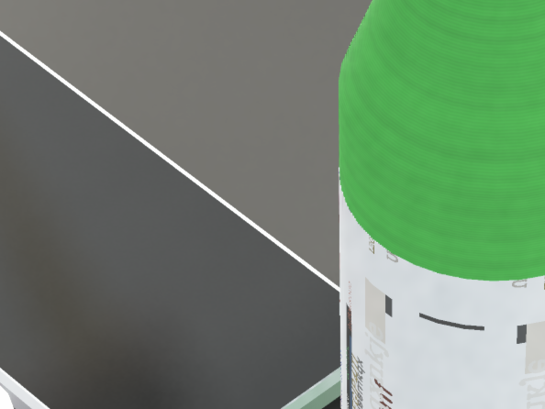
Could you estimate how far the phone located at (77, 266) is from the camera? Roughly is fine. 87 centimeters
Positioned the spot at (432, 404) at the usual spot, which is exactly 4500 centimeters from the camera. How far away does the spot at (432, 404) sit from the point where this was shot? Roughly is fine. 4500 centimeters can't be right. It looks like about 75 centimeters.
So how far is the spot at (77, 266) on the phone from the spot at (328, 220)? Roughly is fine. 6 centimeters
